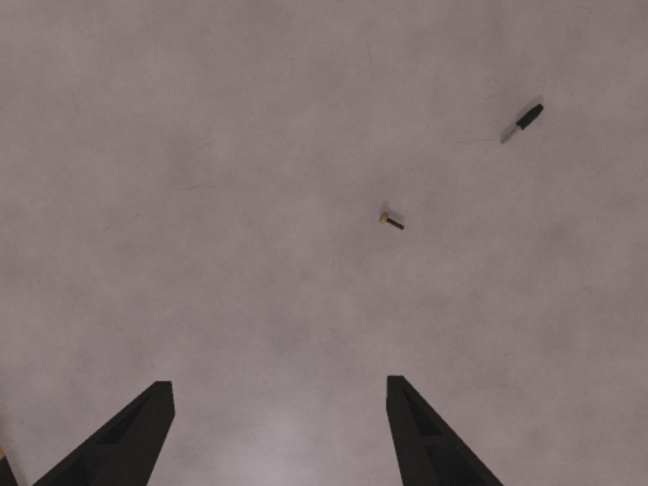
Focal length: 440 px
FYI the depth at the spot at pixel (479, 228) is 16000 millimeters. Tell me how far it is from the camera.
Roughly 358 millimeters. The 16000 millimeters figure must have the wrong number or unit.
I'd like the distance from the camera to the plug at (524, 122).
~330 millimeters
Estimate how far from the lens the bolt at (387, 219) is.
~347 millimeters
